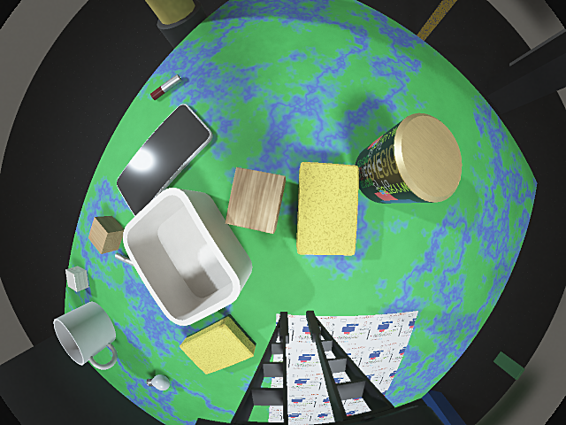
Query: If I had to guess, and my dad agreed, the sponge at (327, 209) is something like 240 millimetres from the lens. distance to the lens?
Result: 203 millimetres
